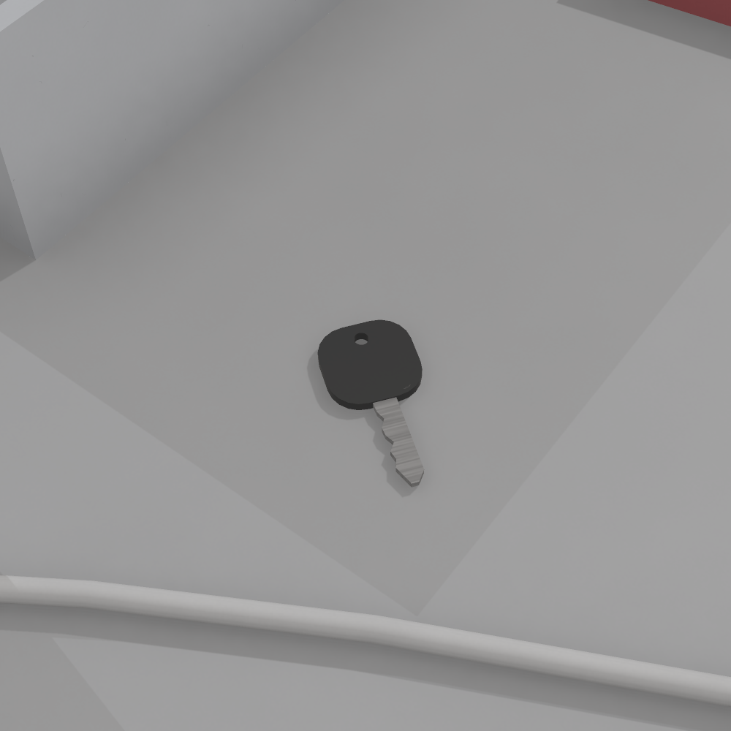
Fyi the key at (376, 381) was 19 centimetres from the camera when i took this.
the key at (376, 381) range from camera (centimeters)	19
